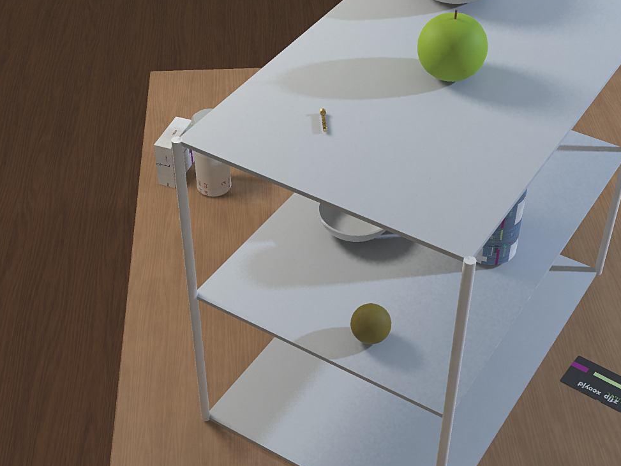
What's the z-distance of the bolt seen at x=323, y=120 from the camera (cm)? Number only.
105.1
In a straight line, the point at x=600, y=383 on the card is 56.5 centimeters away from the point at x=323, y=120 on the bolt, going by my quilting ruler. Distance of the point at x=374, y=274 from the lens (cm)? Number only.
120.3
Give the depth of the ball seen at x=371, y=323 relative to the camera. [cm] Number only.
109.6
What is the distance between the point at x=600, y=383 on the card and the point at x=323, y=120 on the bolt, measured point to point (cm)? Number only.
56.5
